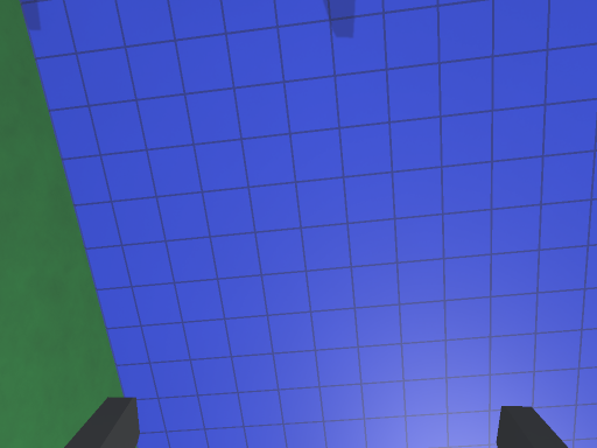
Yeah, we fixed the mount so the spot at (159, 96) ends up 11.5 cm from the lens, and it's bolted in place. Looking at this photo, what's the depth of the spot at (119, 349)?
13.7 cm
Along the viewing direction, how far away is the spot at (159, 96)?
11.5 cm
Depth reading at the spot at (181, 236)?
12.6 cm
